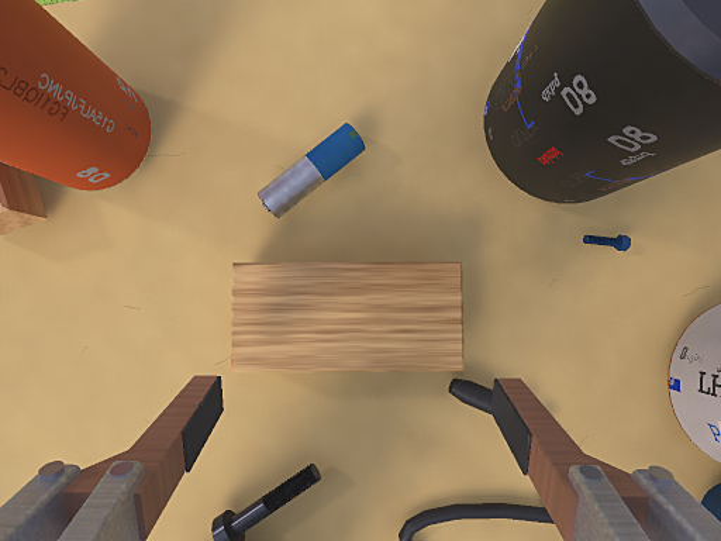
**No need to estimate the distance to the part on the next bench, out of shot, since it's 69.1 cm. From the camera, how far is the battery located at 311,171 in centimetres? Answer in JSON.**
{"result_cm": 18.2}

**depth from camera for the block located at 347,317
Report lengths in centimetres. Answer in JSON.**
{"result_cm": 16.6}

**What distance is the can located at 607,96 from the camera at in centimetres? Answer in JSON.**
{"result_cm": 11.4}

